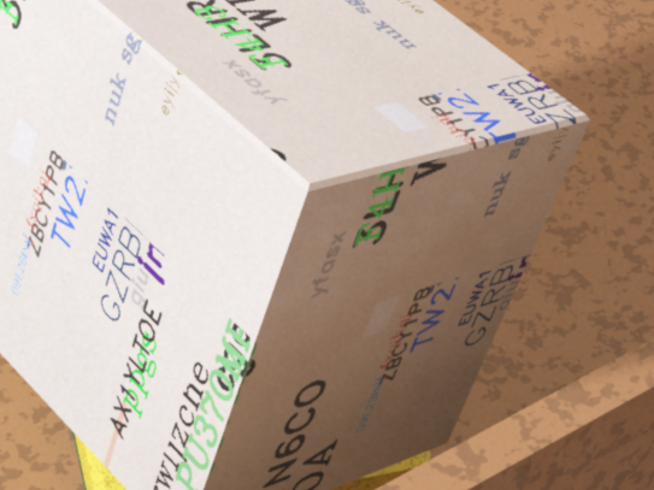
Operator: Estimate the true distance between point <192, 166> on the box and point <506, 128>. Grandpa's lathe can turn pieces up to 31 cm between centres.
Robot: About 5.3 cm.
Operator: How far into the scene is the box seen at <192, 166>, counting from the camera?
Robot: About 29.8 cm.
